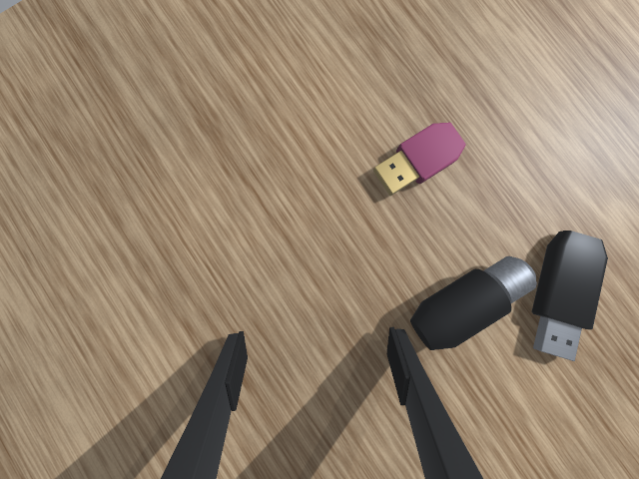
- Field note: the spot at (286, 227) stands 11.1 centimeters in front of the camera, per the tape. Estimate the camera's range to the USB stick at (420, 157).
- 10.6 centimeters
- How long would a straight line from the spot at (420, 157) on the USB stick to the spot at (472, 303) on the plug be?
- 4.9 centimeters
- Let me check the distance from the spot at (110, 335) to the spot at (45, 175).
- 6.2 centimeters
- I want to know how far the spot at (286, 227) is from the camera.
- 11.1 centimeters
